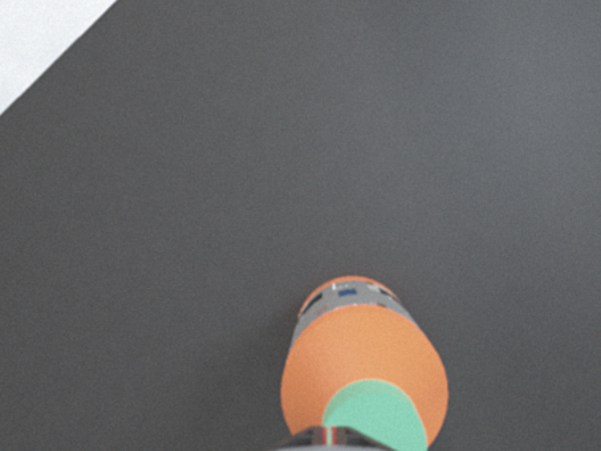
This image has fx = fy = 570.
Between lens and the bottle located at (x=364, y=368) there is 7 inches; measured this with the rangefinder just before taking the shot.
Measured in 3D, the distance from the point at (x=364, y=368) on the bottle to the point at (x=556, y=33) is 8 inches.
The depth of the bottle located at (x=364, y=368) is 7 inches.
